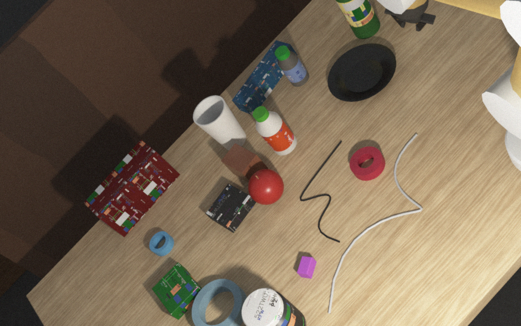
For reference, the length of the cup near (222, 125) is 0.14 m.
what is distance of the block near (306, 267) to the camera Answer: 1.58 m
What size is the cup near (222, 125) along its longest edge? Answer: 0.14 m
